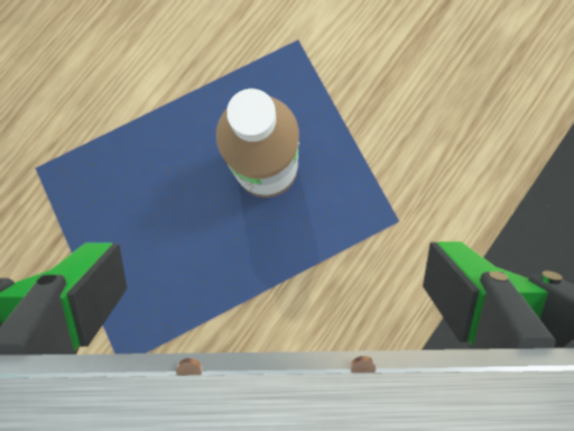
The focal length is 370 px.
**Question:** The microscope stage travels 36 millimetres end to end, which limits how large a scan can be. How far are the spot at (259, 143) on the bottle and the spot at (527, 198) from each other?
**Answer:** Approx. 1242 millimetres

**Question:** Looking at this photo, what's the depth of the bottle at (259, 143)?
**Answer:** Approx. 247 millimetres

